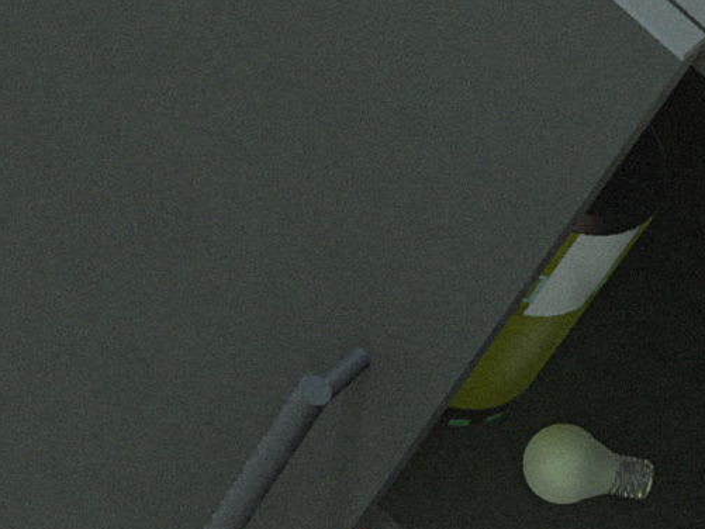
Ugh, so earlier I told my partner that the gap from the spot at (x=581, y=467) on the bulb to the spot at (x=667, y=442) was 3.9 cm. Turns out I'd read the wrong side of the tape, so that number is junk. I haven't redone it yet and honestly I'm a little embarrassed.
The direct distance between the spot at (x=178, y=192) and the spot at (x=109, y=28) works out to 5.7 cm.
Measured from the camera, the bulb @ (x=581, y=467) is 119 cm away.
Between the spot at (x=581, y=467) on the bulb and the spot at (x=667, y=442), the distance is 6.2 cm.
